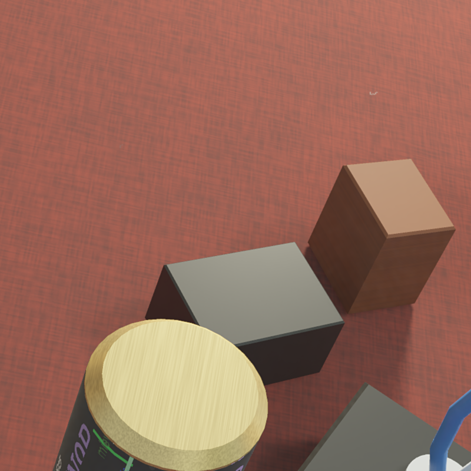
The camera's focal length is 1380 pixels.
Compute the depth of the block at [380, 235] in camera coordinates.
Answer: 0.588 metres or so.
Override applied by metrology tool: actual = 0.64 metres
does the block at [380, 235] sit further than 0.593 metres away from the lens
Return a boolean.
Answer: true
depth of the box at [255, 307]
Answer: The depth is 0.605 metres.
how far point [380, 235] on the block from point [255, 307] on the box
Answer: Straight line: 0.073 metres.
